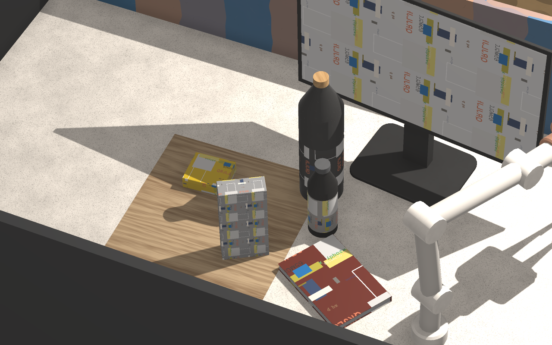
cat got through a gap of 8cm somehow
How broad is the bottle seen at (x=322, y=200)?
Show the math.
Distance ≈ 351.2 cm
Edge pixels: (307, 198), (337, 198)
Size in pixels = 337 - 307 = 30 px
Focal length ≈ 1830 px
Physical size = distance × size in pixels / focal length = 351.2 × 30 / 1830 = 5.8 cm
